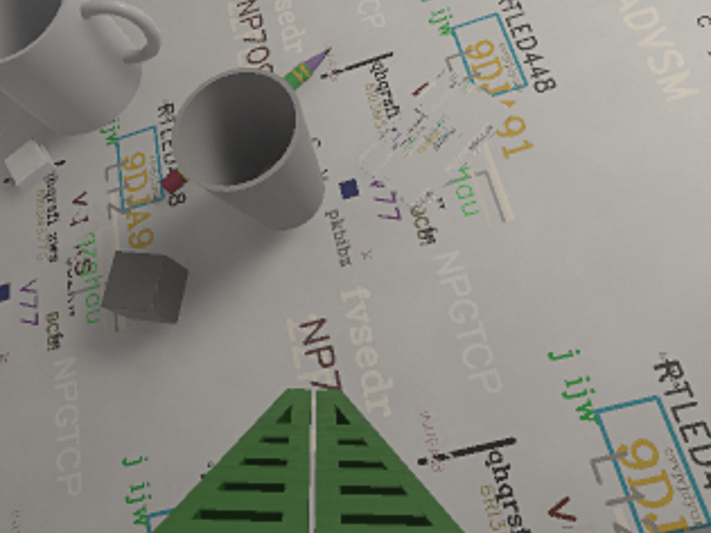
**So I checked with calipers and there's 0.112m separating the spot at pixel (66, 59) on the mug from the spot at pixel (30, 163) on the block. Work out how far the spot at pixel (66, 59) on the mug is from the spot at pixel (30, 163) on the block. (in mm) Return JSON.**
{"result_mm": 112}

